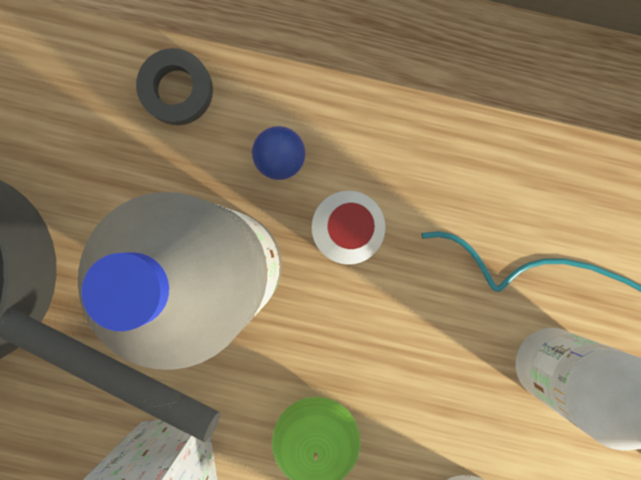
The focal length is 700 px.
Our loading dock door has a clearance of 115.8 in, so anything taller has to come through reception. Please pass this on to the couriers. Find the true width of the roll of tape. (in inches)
Roughly 2.4 in

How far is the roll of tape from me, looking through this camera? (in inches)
Roughly 22 in

